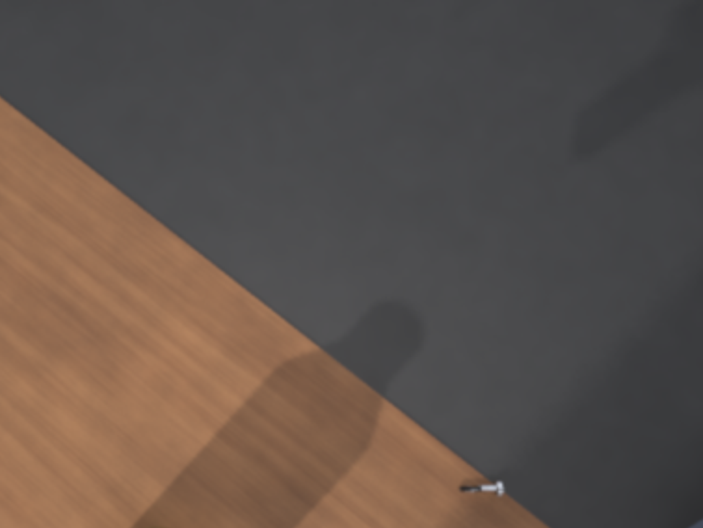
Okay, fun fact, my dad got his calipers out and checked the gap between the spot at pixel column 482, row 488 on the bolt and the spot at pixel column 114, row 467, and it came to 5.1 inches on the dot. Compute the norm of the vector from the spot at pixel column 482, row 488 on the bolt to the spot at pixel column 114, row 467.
5.1 inches.
